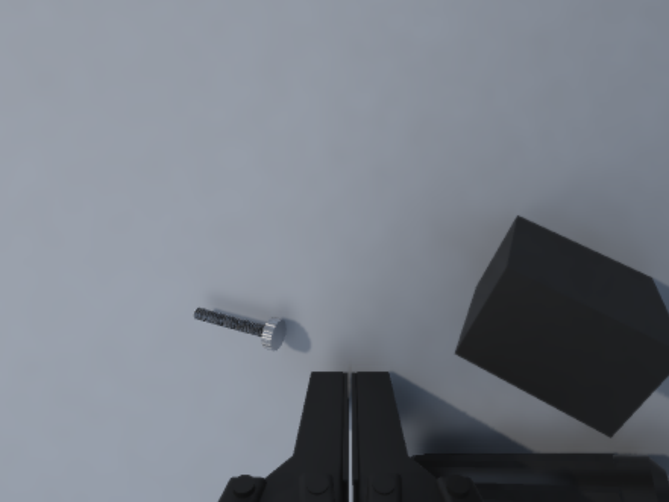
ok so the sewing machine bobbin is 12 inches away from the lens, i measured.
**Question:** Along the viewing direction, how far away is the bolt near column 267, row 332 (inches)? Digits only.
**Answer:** 5.4

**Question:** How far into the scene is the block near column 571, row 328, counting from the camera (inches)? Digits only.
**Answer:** 3.2

